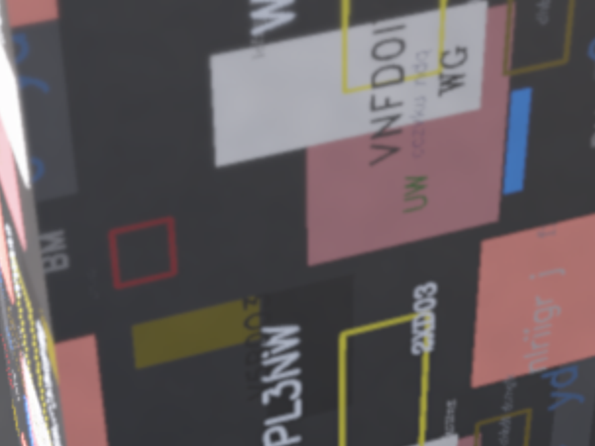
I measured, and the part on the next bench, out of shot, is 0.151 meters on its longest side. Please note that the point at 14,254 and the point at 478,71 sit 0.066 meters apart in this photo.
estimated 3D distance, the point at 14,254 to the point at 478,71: 0.066 meters.
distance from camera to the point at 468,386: 0.216 meters.
